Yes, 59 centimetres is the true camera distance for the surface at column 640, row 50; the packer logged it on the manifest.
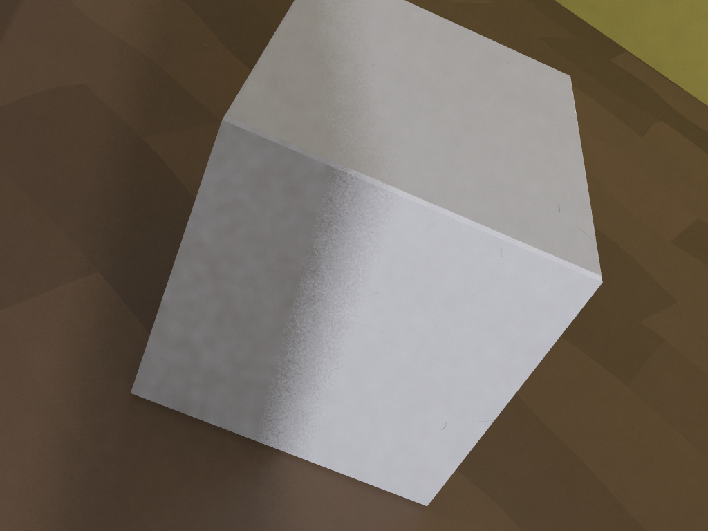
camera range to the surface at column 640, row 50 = 59 centimetres
